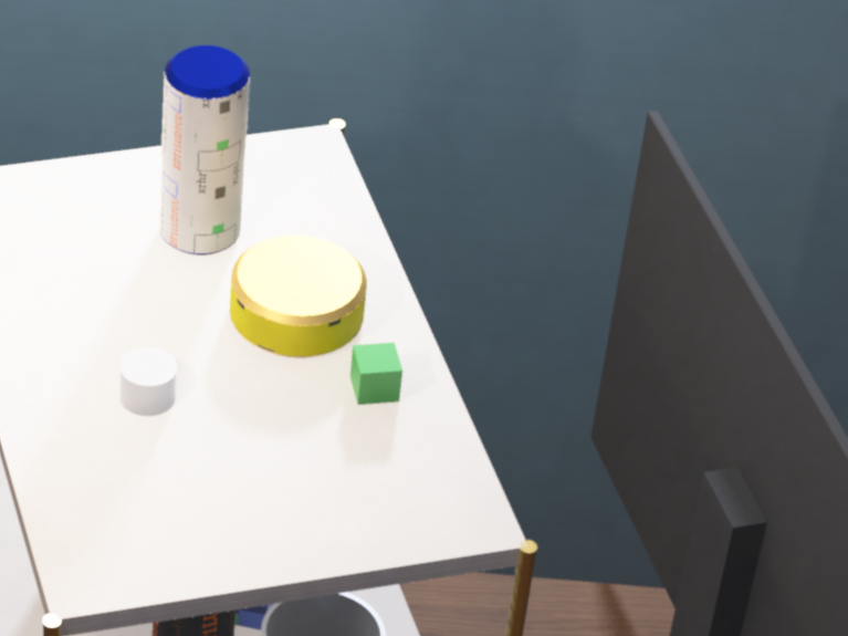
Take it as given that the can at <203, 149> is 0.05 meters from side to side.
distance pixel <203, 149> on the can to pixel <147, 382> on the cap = 0.16 meters
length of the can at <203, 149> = 0.13 meters
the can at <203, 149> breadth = 0.05 meters
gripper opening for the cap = 0.03 meters
